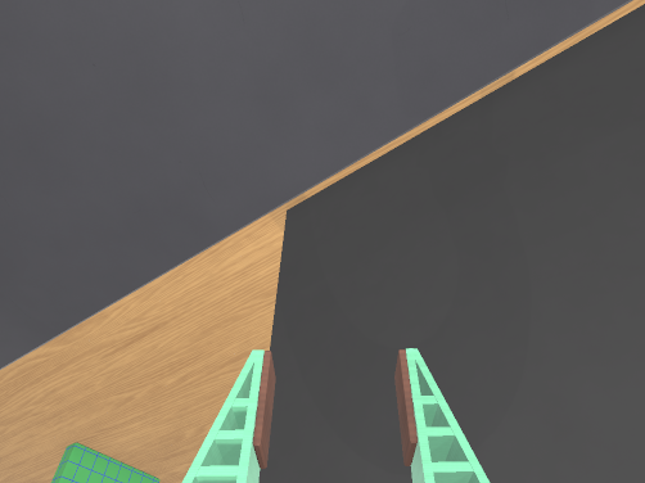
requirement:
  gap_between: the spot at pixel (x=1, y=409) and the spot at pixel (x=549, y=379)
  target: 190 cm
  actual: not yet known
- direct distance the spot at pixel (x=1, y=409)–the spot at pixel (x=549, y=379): 176.1 cm
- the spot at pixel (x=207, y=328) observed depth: 131 cm
